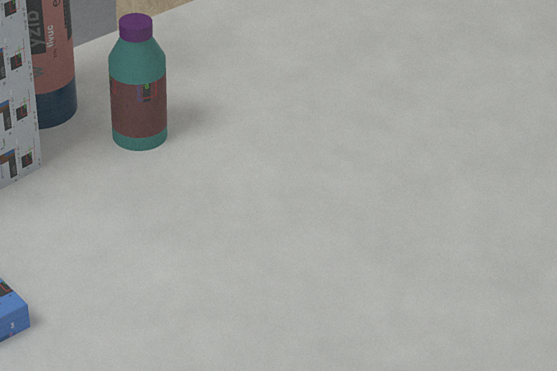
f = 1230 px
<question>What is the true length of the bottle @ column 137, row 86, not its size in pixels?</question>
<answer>130 mm</answer>
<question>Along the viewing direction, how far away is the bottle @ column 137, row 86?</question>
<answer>1104 mm</answer>
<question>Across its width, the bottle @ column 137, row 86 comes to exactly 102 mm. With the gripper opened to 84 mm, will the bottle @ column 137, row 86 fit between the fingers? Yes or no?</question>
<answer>no</answer>
